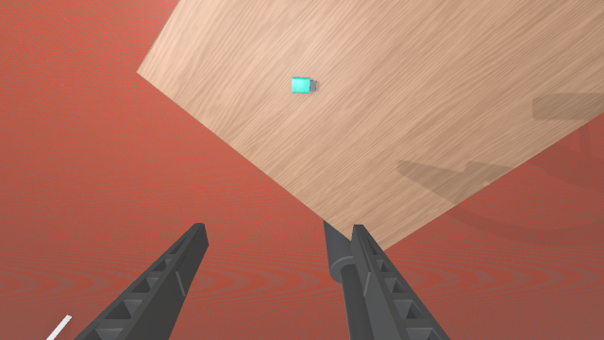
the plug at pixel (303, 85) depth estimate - 329 millimeters
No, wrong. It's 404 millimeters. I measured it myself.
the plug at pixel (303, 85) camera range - 404 millimeters
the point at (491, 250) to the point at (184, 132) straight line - 2844 millimeters
